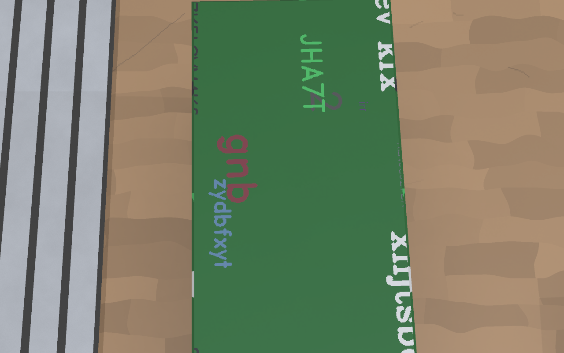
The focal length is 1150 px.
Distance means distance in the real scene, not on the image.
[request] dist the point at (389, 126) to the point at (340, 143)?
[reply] approx. 1.6 cm
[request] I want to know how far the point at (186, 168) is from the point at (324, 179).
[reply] approx. 10 cm
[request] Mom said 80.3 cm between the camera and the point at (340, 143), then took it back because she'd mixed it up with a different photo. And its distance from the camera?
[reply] approx. 35.8 cm
